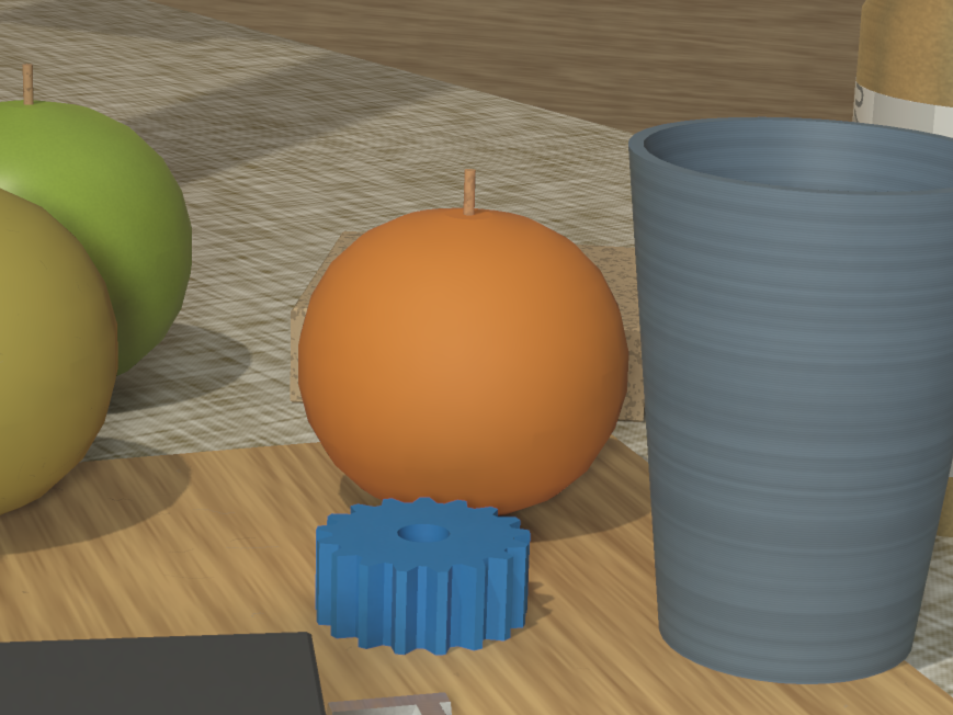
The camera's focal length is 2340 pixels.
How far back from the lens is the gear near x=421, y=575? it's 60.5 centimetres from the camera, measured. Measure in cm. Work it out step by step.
Depth = 60.5 cm (given)
So the depth is 60.5 cm.
